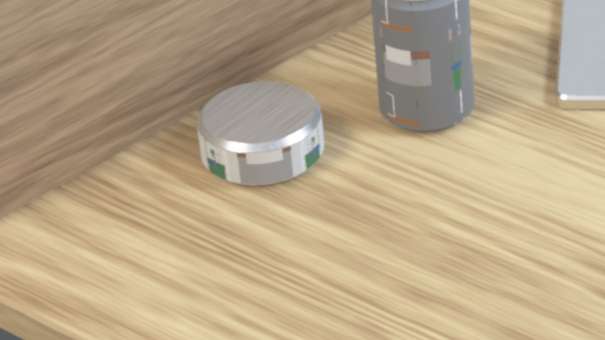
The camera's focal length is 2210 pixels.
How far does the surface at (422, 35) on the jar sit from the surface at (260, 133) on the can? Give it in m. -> 0.13 metres
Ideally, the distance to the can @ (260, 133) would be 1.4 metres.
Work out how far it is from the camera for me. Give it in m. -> 1.49 metres
